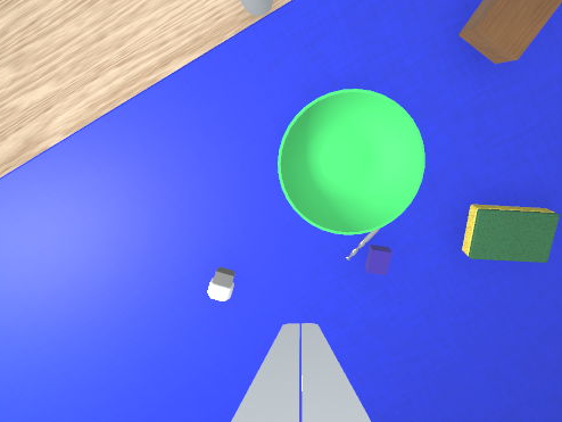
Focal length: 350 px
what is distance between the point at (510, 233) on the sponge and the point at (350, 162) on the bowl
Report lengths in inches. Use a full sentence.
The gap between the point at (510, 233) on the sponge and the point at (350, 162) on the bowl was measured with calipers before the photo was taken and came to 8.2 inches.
Going straight from the point at (510, 233) on the sponge to the point at (350, 162) on the bowl covers 8.2 inches.
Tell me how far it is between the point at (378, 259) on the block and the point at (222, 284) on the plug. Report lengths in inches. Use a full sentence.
Going straight from the point at (378, 259) on the block to the point at (222, 284) on the plug covers 7.7 inches.
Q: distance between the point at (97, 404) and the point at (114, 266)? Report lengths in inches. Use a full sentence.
Measured point to point, the point at (97, 404) and the point at (114, 266) are 8.8 inches apart.
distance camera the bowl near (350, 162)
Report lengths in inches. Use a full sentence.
The camera sees the bowl near (350, 162) at a depth of 16.1 inches.
